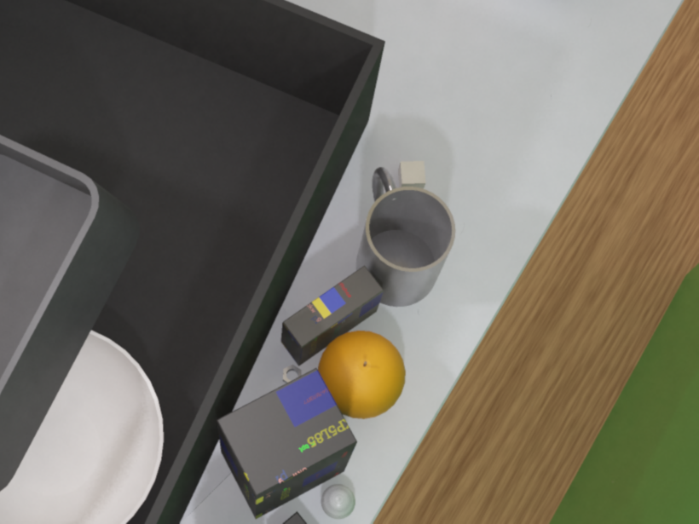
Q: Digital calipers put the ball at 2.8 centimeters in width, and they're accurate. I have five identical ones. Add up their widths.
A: 14 centimeters
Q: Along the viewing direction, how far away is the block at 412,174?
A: 121.3 centimeters
